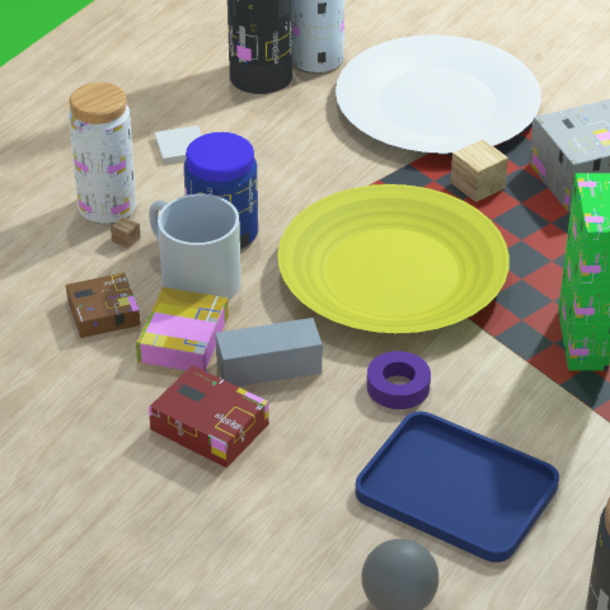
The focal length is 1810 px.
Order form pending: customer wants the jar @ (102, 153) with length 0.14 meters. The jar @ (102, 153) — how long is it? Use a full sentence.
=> The overall length of the jar @ (102, 153) works out to 0.16 meters.
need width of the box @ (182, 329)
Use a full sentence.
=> The width of the box @ (182, 329) is 0.07 meters.
